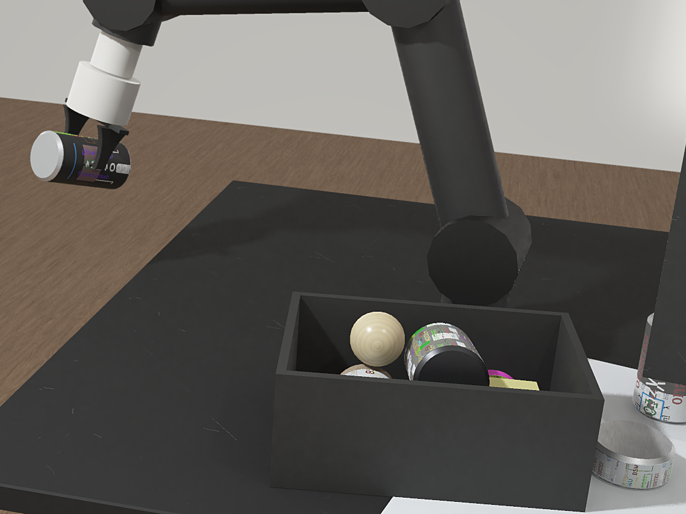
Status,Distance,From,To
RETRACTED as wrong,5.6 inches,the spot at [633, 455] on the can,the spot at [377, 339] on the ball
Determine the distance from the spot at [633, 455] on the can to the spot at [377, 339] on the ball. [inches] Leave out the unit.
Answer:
10.8
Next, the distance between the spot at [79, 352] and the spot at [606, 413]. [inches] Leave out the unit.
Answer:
24.2
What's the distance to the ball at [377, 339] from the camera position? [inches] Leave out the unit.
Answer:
42.1
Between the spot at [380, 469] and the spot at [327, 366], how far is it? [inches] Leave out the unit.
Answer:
7.9
